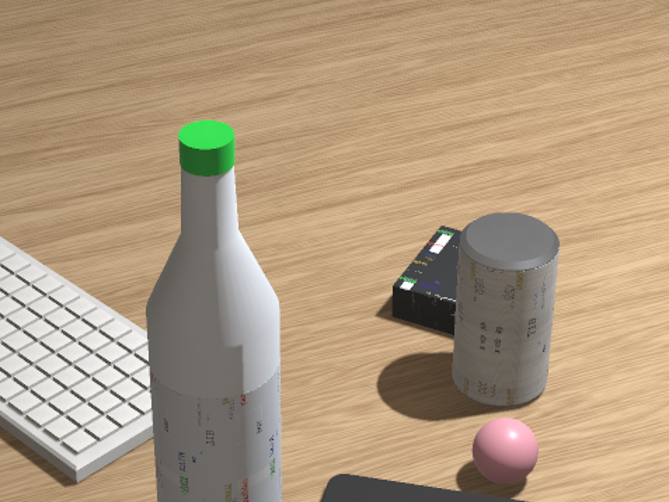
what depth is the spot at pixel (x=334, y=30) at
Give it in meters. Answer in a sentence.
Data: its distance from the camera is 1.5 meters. The spot at pixel (x=334, y=30) is at a depth of 1.5 meters.
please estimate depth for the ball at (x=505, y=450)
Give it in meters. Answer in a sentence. The distance from the camera to the ball at (x=505, y=450) is 1.044 meters.
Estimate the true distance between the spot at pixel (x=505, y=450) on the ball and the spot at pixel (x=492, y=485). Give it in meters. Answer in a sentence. The distance from the spot at pixel (x=505, y=450) on the ball to the spot at pixel (x=492, y=485) is 0.031 meters.
